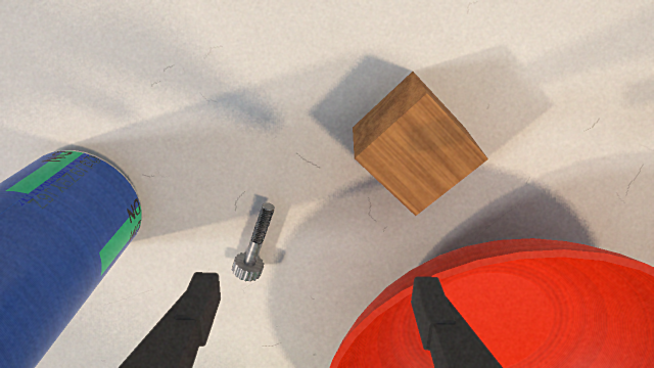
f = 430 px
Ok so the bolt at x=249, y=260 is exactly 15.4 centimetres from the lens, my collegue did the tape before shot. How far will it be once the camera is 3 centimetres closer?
12.4 centimetres
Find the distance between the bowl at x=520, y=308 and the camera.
16.6 centimetres
